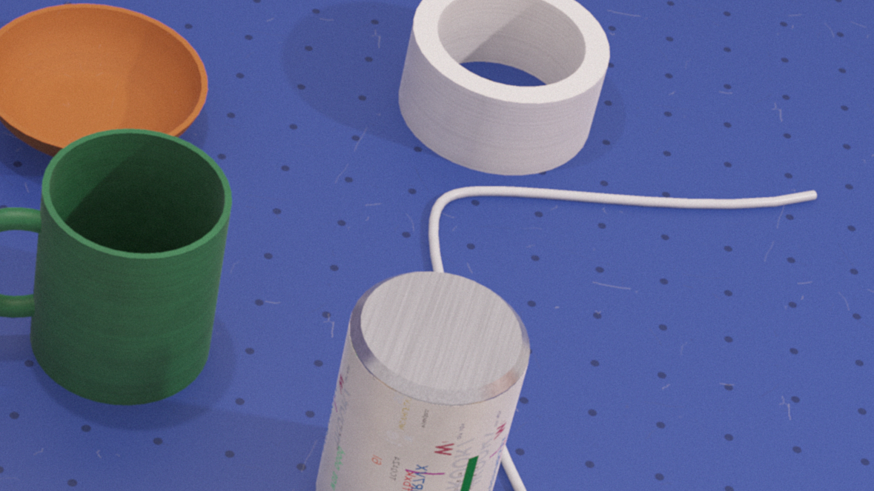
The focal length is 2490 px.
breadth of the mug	11.9 centimetres
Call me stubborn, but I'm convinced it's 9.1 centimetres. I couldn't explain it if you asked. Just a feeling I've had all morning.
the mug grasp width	11.9 centimetres
